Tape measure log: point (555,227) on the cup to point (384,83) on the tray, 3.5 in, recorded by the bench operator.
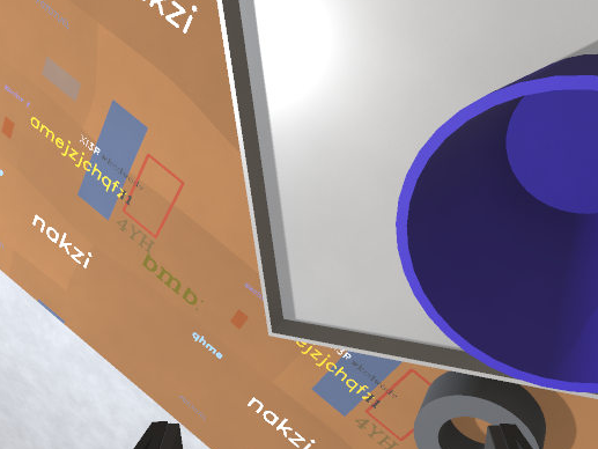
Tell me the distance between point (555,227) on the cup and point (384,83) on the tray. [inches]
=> 3.5 in
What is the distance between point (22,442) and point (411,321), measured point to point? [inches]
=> 92.9 in
